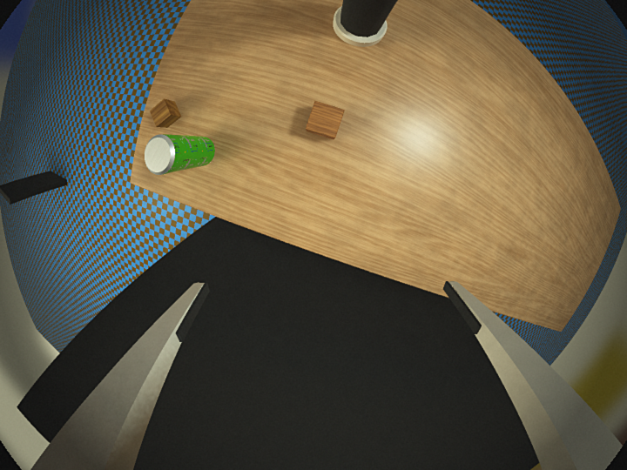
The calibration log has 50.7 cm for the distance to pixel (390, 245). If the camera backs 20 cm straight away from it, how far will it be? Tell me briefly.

That would be 70.7 cm.

